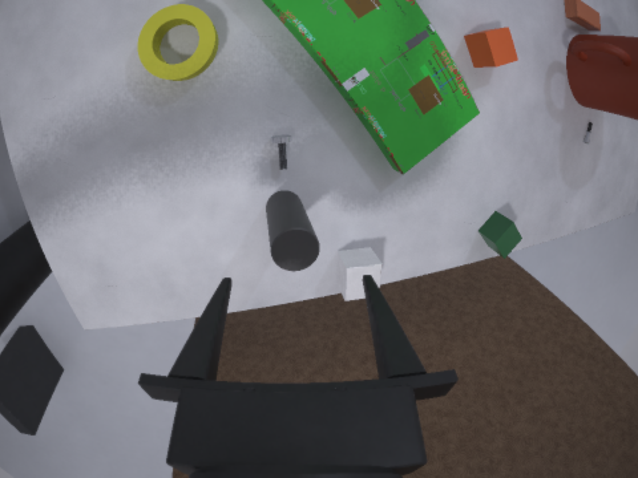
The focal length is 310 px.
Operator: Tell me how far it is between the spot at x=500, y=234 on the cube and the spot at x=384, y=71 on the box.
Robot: 187 millimetres.
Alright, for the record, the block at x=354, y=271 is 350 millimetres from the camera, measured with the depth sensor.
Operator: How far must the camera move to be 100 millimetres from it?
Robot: 250 millimetres.
